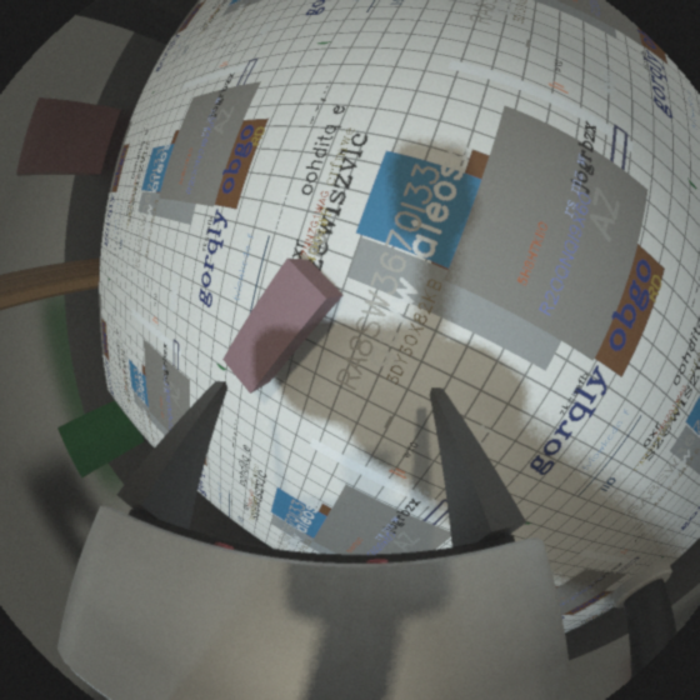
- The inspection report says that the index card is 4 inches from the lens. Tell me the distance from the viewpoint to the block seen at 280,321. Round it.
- roughly 6 inches
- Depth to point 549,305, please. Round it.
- roughly 4 inches
